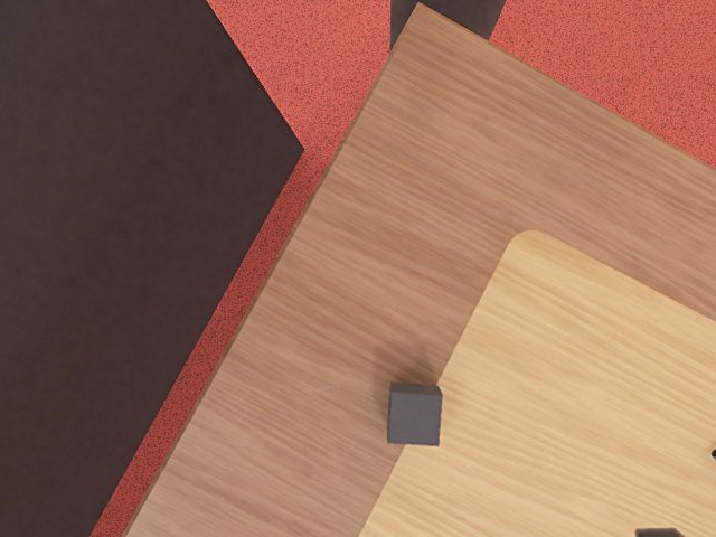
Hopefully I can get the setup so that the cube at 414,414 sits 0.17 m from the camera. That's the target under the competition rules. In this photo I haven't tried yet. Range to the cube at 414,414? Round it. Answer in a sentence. The depth is 0.21 m.
